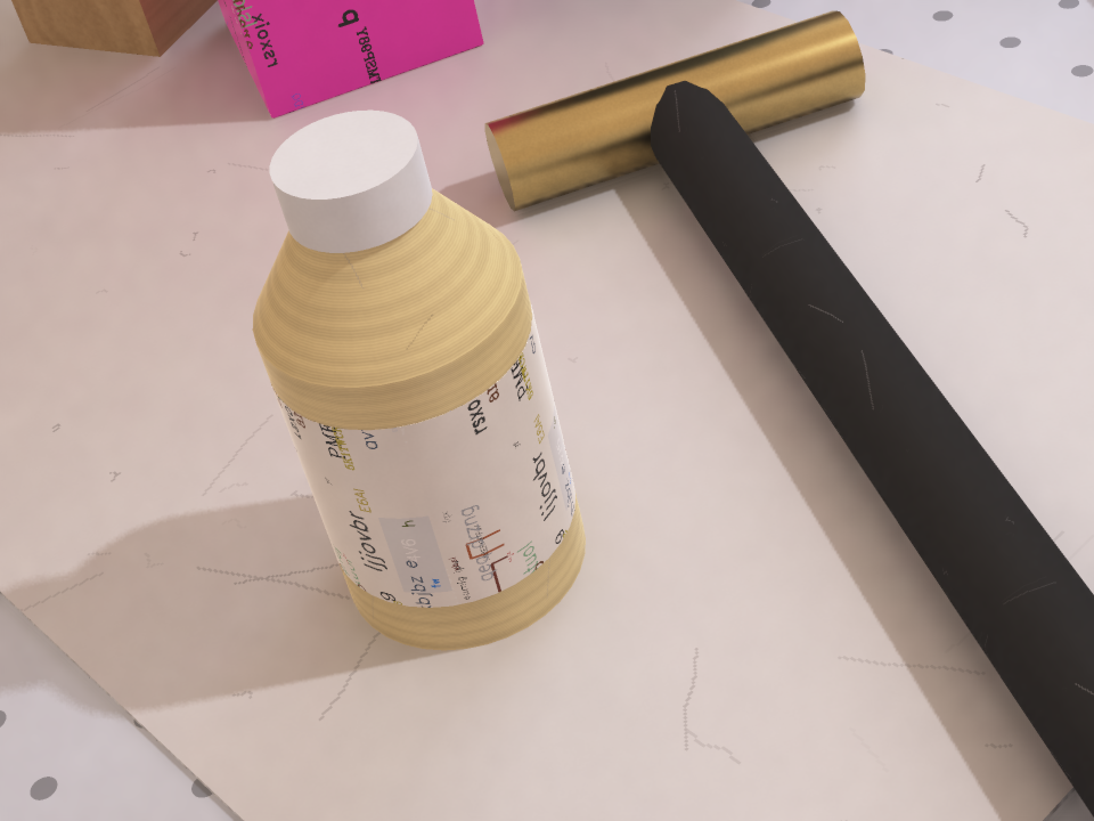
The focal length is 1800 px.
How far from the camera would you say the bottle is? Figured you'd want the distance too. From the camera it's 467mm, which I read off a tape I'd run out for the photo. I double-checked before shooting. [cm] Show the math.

Depth = 46.7 cm (as stated)
So the depth is 46.7 cm.
